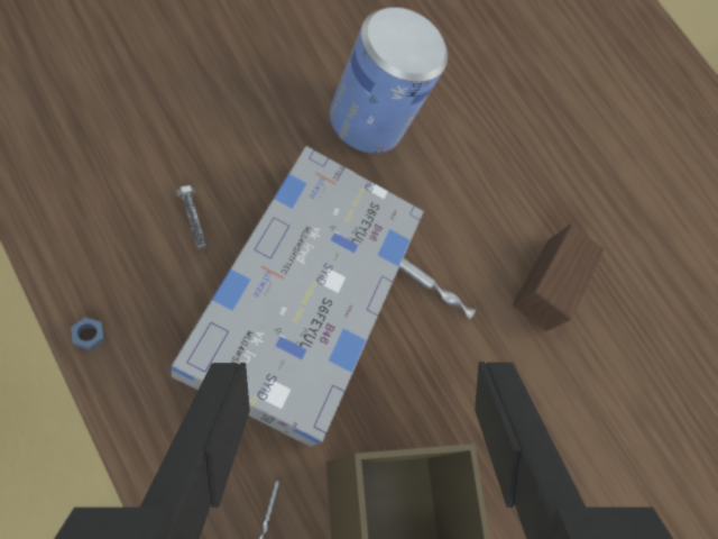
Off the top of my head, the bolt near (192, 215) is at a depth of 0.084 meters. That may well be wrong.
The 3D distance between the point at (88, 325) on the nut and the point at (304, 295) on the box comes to 0.153 meters.
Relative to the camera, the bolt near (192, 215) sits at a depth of 0.445 meters.
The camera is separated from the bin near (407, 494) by 0.419 meters.
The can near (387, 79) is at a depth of 0.437 meters.
